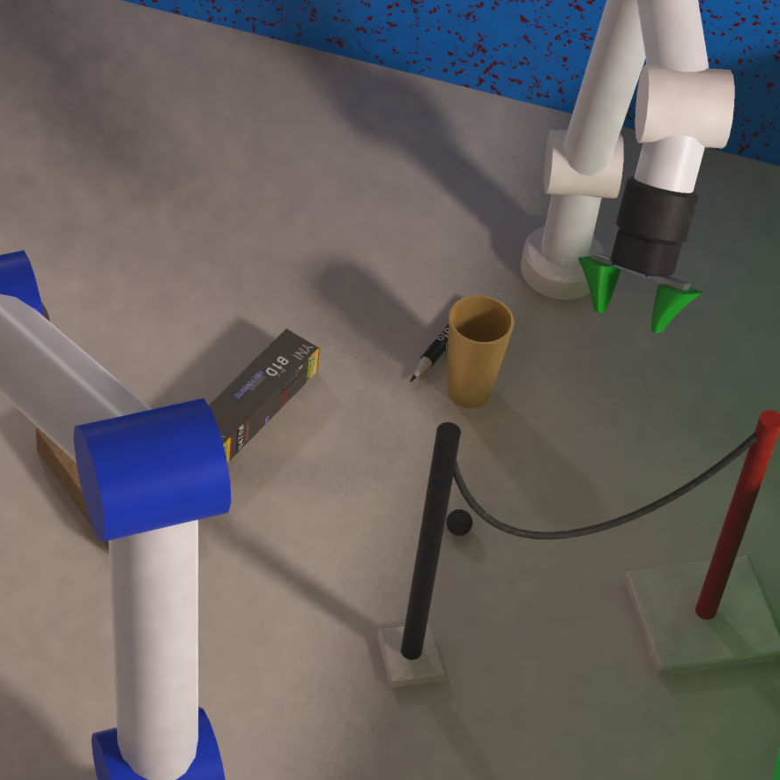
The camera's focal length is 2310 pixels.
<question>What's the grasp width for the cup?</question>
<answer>0.06 meters</answer>
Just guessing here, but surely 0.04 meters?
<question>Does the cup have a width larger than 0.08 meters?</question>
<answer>no</answer>
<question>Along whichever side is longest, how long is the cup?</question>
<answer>0.12 meters</answer>
